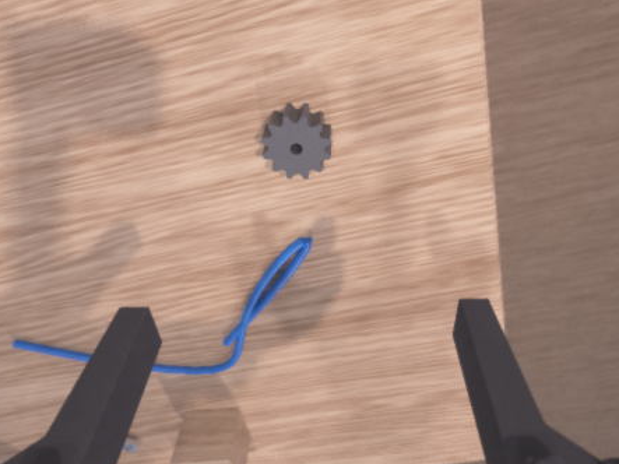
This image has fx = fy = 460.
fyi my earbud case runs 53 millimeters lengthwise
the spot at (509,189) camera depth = 1201 millimeters
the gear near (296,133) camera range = 203 millimeters
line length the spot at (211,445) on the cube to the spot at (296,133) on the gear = 244 millimeters
